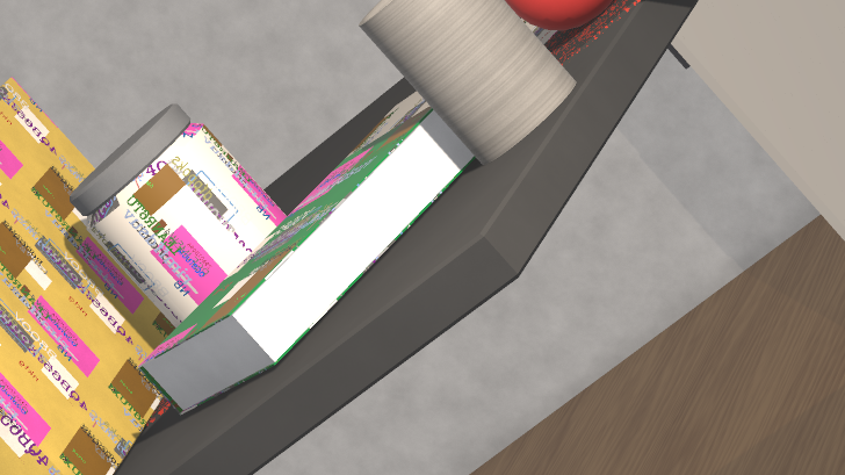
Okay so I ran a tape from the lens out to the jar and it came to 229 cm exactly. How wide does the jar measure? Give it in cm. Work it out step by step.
Depth ≈ 229.0 cm, as given
Edges: (118, 263), (234, 158)
Size in pixels = √((234 − 118)² + (263 − 158)²) = 156 px
Focal length ≈ 3610 px
Actual size = depth × size in pixels / focal length = 229.0 × 156 / 3610 = 9.9 cm
